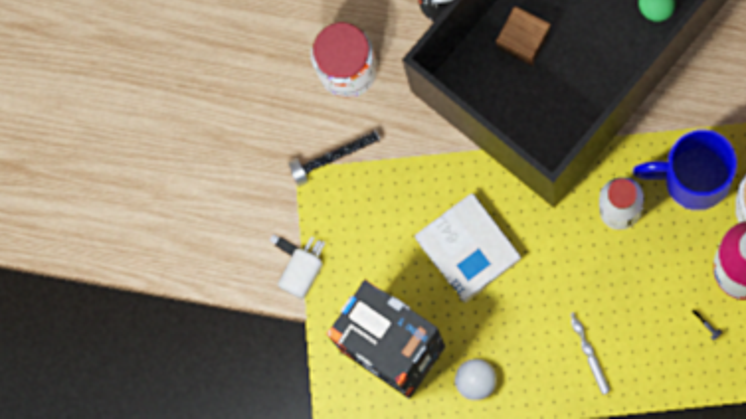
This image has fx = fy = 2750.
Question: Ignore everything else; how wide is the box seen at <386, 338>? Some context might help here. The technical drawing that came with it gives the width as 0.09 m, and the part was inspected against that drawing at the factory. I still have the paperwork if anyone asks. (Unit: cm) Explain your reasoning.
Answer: Physical size = 9.0 cm (given)
So the width is 9.0 cm.
